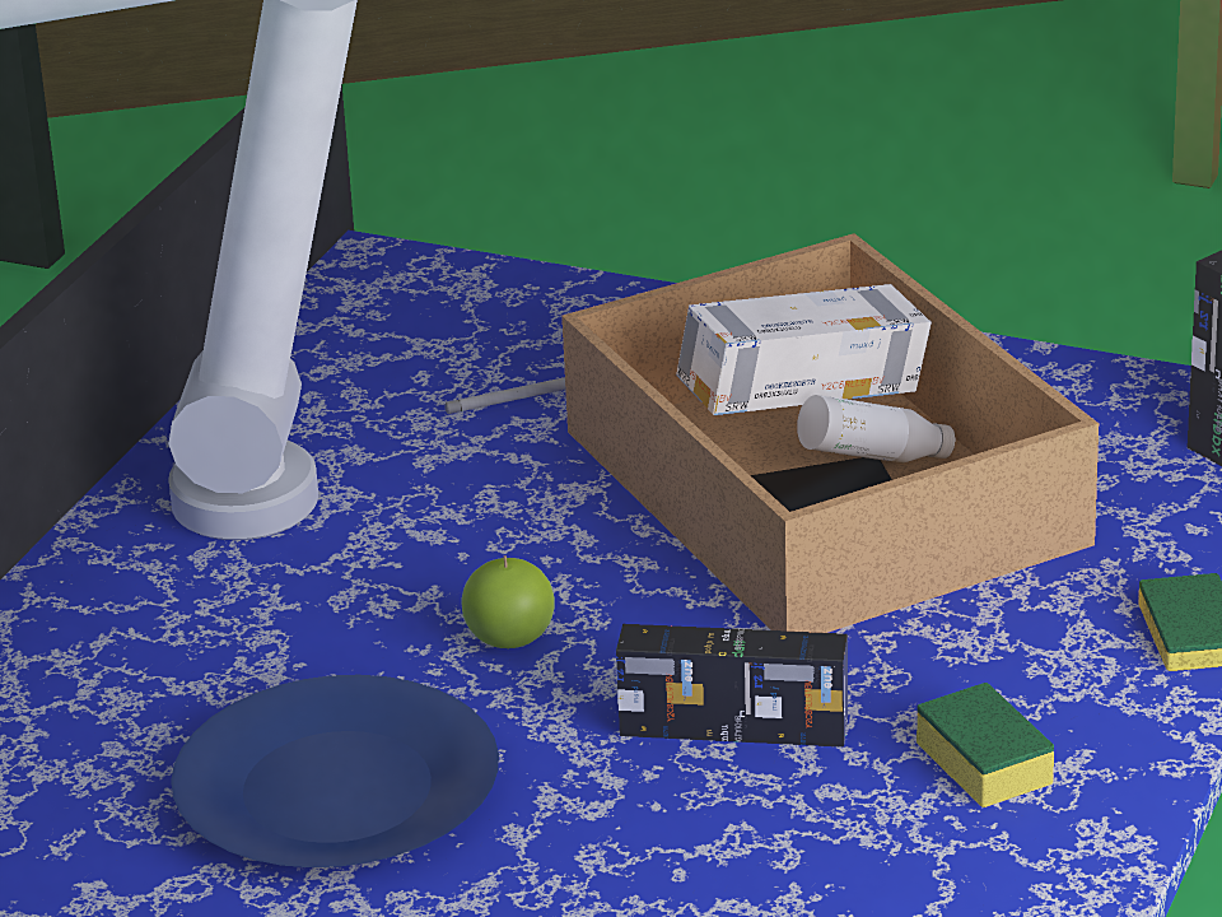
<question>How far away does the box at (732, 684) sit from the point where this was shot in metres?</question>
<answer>about 2.86 m</answer>
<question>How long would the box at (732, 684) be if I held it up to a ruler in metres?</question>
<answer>about 0.18 m</answer>
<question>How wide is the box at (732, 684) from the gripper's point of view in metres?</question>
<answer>about 0.09 m</answer>
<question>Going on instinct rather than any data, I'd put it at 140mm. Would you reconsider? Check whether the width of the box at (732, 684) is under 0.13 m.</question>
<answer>yep</answer>
